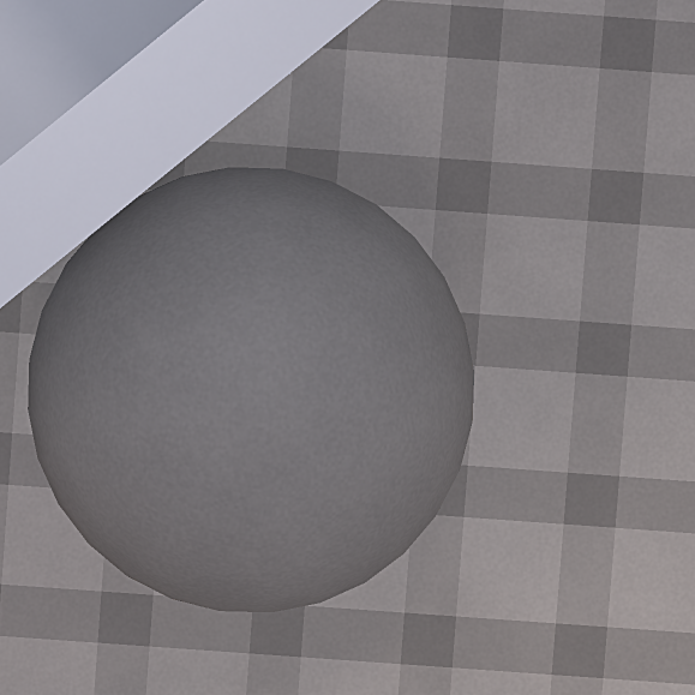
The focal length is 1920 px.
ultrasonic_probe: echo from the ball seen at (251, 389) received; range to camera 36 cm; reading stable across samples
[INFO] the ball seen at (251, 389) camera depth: 36 cm
